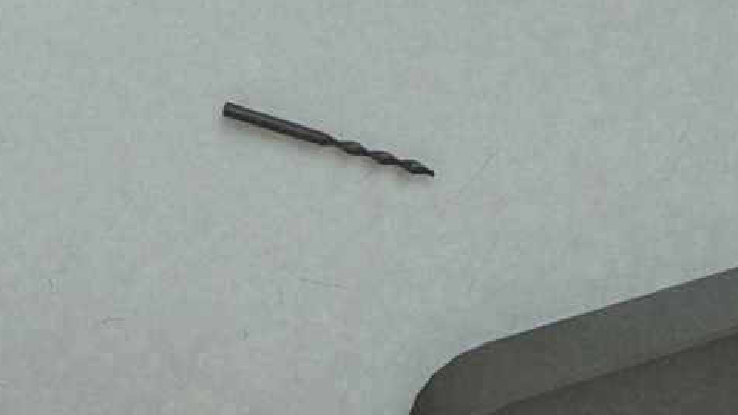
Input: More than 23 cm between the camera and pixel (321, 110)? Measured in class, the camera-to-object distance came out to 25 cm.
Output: Yes.
